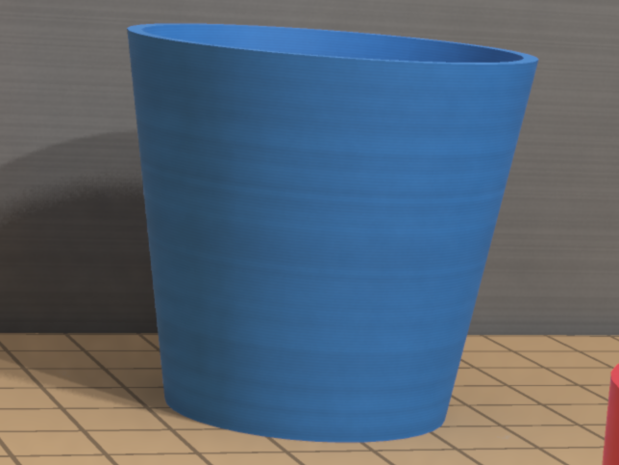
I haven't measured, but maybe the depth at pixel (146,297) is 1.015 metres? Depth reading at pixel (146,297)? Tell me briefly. The scene depth at pixel (146,297) is 0.548 metres.
